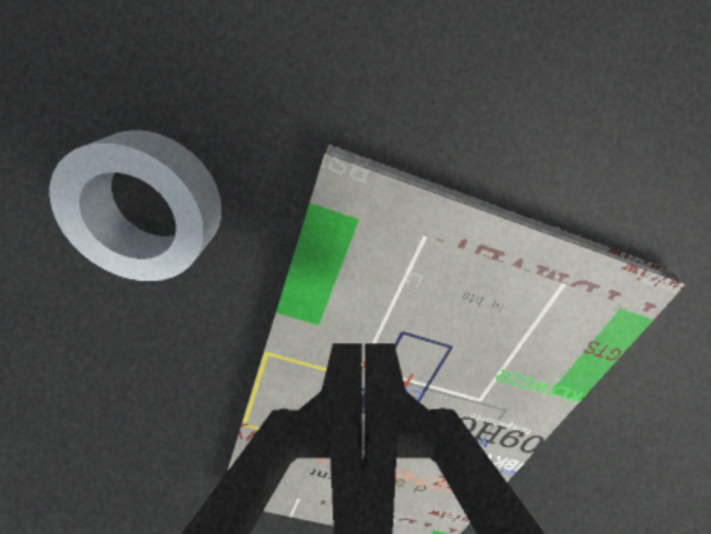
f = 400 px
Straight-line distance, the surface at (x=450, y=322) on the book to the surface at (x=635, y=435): 14.1cm.
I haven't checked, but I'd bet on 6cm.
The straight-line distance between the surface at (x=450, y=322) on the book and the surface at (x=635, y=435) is 14.1cm.
